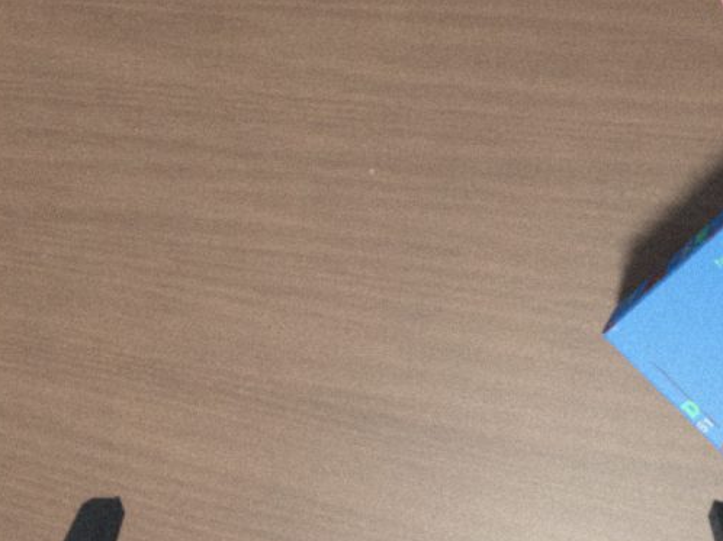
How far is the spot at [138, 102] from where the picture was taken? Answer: 318 mm
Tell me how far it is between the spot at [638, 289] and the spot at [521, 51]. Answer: 76 mm
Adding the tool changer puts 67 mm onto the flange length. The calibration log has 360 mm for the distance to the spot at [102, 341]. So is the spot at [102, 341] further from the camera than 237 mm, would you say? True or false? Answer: true
